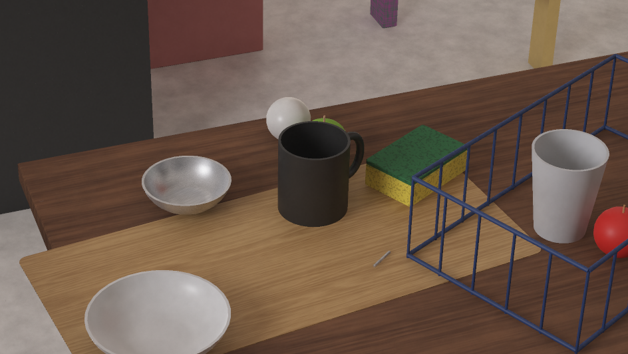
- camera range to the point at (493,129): 5.7ft
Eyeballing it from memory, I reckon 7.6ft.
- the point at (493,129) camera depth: 5.7ft
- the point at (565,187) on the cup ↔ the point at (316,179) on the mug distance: 0.9ft
